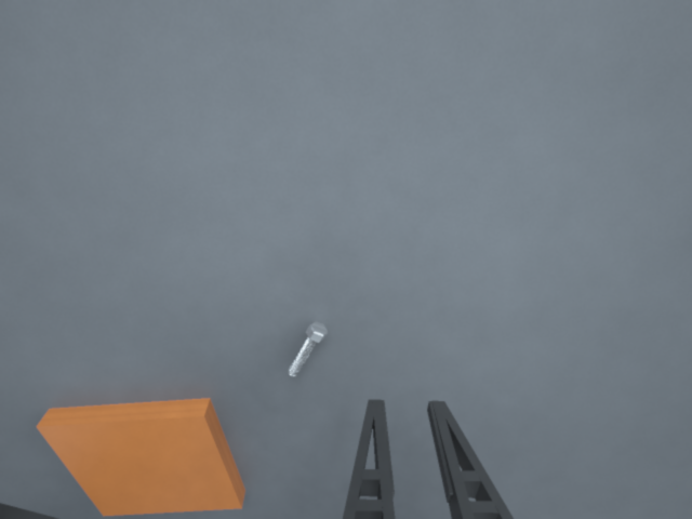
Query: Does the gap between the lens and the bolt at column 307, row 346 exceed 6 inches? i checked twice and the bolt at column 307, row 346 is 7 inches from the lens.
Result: Yep.
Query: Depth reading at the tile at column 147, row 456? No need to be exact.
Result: 8 inches.
